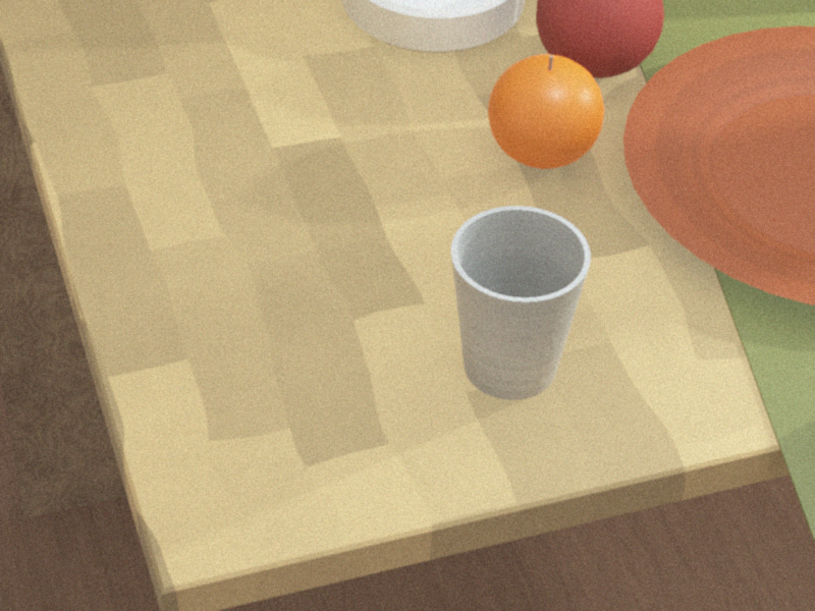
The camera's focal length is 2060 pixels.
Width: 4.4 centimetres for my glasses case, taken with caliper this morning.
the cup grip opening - 6.6 centimetres
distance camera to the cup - 113.7 centimetres
